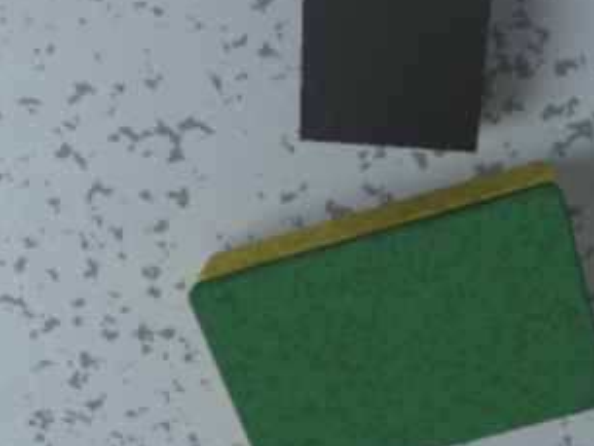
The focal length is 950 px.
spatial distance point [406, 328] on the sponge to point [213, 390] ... 6.7 cm.
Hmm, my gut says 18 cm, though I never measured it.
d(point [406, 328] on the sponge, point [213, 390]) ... 6.7 cm.
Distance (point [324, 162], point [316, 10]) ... 4.4 cm.
